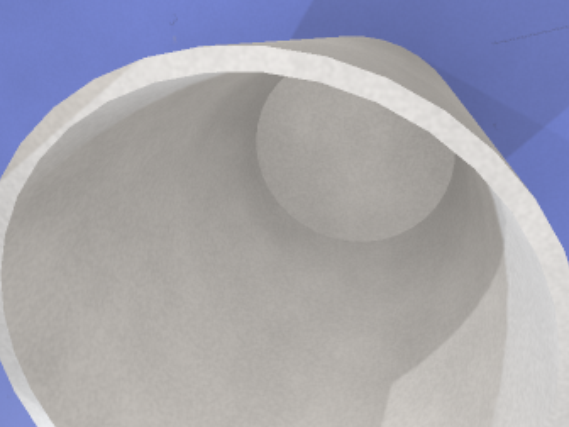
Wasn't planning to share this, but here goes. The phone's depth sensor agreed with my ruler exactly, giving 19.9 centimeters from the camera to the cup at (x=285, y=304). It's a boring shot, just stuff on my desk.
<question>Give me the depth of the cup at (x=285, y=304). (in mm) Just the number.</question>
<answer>199</answer>
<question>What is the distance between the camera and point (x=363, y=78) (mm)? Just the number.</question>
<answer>90</answer>
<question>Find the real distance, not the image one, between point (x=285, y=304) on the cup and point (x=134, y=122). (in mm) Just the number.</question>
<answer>89</answer>
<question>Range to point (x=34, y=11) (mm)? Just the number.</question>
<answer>228</answer>
